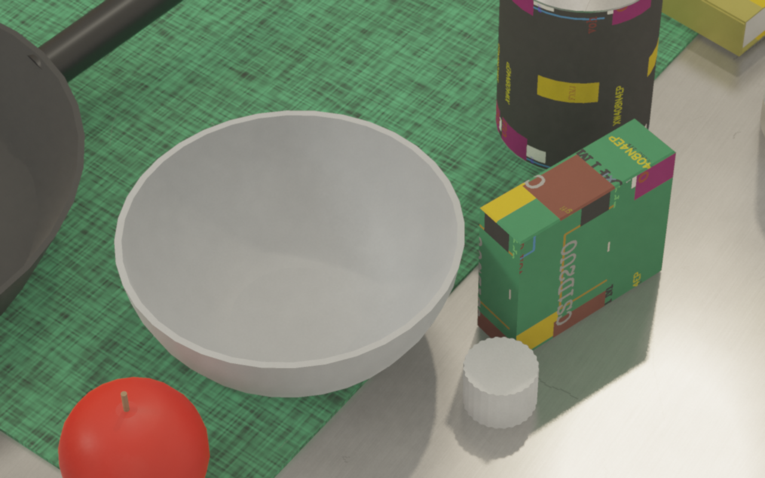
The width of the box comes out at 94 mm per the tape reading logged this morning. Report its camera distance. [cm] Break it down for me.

Real span ≈ 9.4 cm (as stated)
Edge pixels: (478, 296), (673, 175)
Span in pixels = √((673 − 478)² + (296 − 175)²) = 229 px
Focal length ≈ 2050 px
Depth = focal length × real span ÷ span in pixels = 2050 × 9.4 ÷ 229 = 84.1 cm
